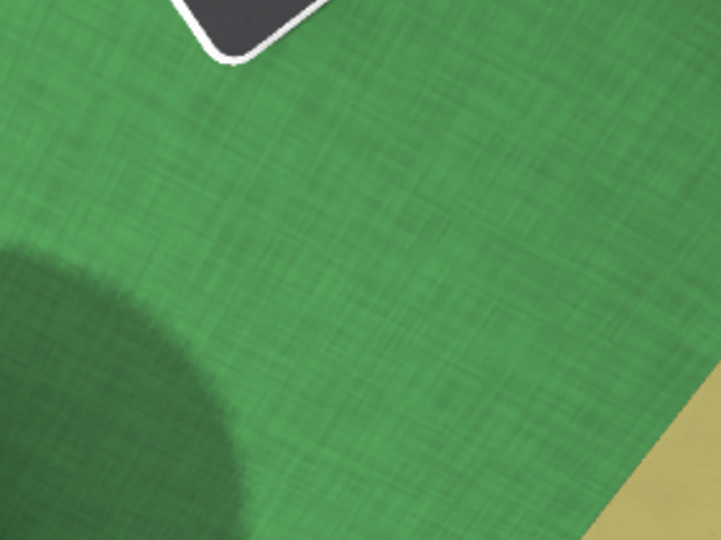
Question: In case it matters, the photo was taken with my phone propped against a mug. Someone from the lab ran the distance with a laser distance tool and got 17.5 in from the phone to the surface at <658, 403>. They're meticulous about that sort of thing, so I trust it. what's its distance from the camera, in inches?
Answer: 17.5 in.

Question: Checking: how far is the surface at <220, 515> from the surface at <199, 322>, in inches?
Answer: 4 in.

